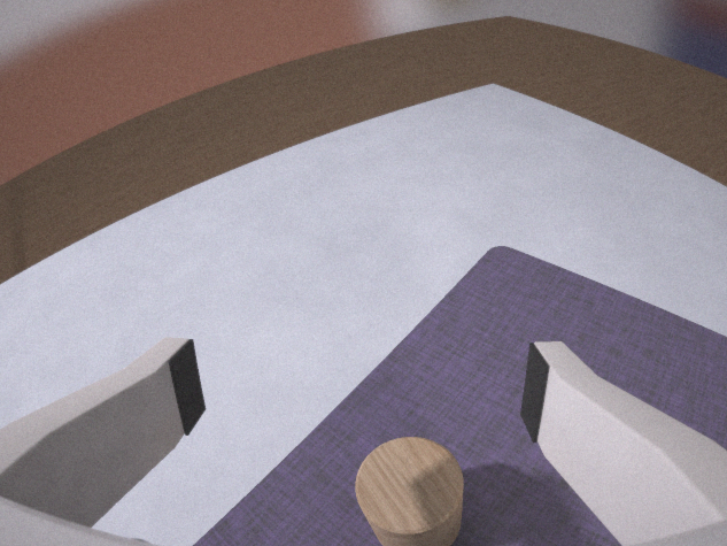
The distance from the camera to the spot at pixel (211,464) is 25.9 cm.
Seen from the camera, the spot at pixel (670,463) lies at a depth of 5.9 cm.
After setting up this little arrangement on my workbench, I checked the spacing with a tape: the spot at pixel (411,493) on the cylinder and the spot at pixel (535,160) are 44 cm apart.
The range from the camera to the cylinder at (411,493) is 18.6 cm.
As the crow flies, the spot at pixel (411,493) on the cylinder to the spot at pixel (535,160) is 44 cm.
